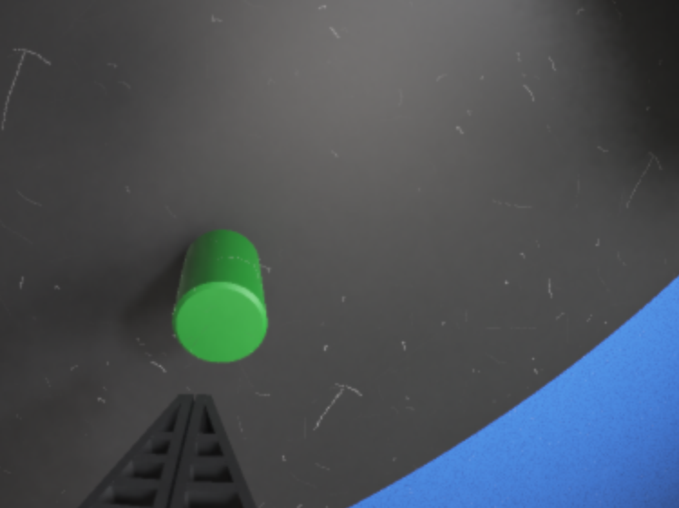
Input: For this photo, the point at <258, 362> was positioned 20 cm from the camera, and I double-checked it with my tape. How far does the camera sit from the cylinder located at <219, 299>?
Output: Approximately 13.2 cm
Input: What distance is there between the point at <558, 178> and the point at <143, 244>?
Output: Approximately 17.9 cm
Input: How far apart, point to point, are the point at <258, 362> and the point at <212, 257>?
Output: Approximately 7.1 cm
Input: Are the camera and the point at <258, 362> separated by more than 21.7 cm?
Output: No
